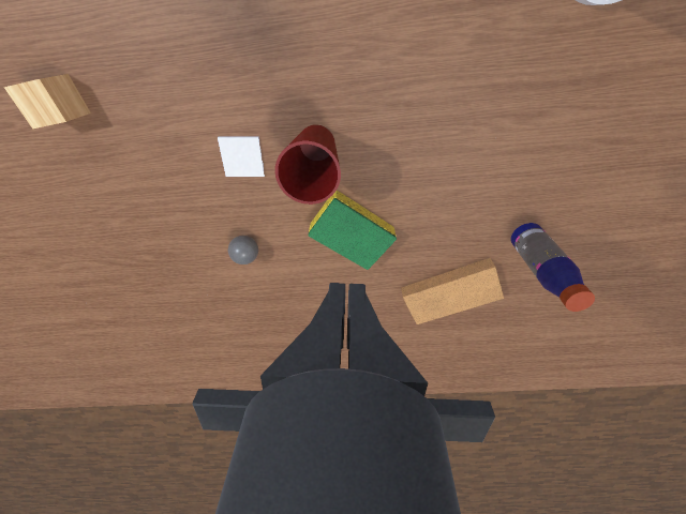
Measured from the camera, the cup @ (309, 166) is 40.7 cm away.
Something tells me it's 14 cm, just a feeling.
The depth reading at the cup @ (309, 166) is 40.7 cm.
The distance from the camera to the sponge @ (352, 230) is 44.8 cm.
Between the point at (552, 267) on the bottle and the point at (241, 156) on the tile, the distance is 40.3 cm.
